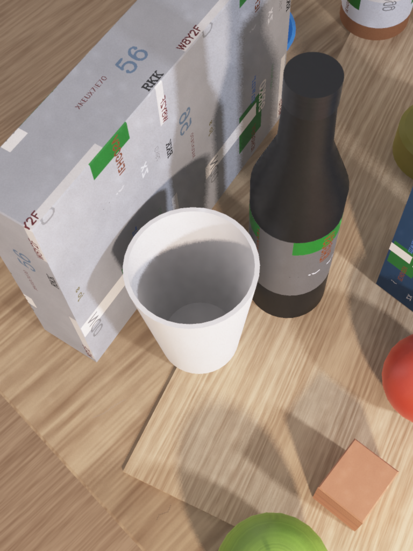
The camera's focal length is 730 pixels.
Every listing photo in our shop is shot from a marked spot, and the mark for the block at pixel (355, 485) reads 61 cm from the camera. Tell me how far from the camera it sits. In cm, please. 61 cm
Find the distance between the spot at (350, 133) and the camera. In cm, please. 83.5 cm
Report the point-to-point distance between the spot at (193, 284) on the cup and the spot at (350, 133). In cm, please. 27.6 cm
